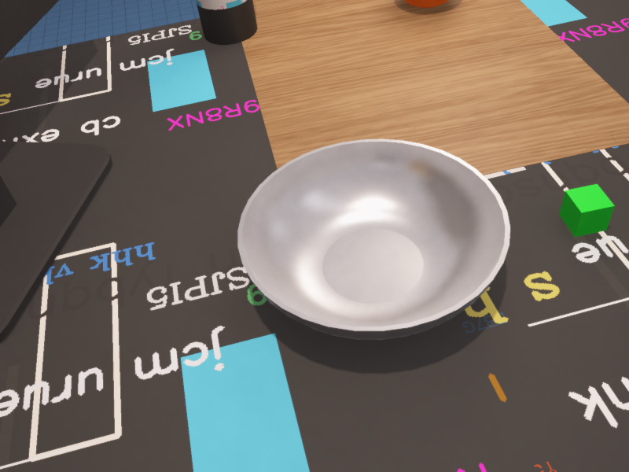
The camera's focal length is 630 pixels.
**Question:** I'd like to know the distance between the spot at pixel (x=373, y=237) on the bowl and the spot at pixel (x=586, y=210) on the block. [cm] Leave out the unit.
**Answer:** 14.4

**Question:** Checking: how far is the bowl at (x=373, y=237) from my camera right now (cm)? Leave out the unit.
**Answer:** 45.1

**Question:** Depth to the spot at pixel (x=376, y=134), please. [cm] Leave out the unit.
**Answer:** 54.4

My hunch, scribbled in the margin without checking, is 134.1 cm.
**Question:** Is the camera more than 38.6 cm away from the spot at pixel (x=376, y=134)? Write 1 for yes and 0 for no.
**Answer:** 1

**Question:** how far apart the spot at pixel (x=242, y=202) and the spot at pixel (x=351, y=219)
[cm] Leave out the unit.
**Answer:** 9.1

